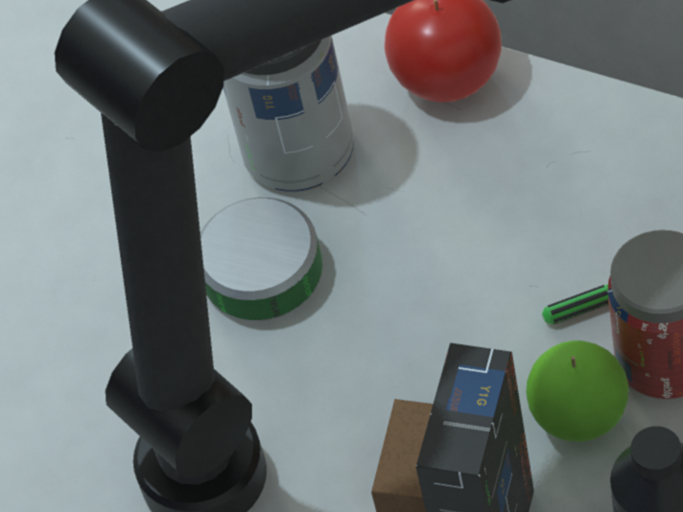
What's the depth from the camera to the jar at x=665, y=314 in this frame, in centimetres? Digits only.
174

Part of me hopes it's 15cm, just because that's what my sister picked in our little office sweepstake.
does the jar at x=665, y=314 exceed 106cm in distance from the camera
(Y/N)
Y.

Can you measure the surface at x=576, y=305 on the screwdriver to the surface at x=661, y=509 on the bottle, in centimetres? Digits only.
23

